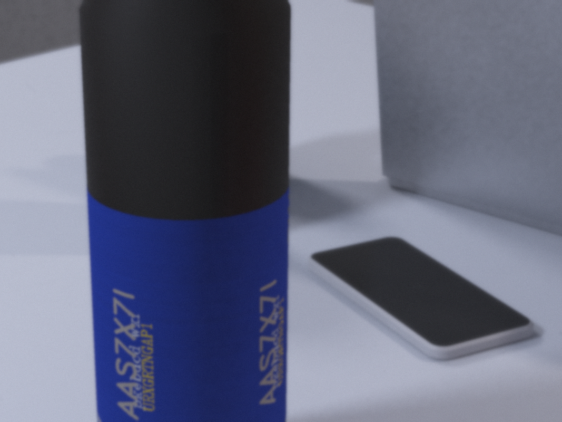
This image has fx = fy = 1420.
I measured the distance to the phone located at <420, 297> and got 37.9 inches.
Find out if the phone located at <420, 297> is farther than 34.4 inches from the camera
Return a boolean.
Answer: True
